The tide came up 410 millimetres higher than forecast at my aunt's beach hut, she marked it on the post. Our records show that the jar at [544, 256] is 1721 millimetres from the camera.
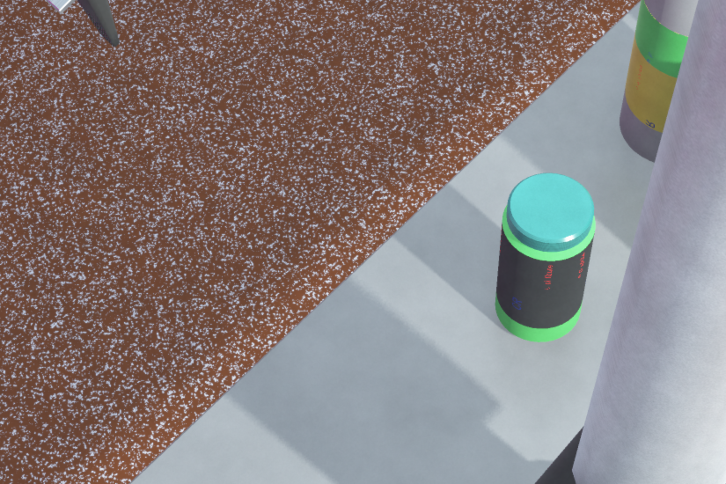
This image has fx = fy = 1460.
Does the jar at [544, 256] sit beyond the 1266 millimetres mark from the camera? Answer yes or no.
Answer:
yes
